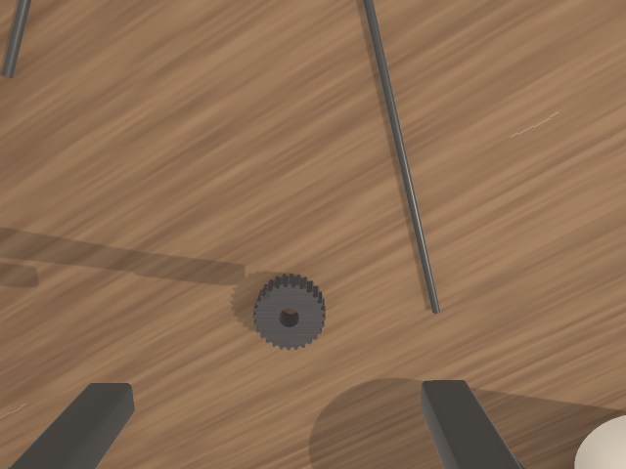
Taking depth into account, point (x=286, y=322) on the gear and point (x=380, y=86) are 3.6 in apart.
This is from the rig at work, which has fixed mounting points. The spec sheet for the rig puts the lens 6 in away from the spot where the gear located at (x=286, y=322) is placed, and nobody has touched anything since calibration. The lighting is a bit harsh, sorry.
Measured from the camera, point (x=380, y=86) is 5.4 in away.
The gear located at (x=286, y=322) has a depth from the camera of 6 in.
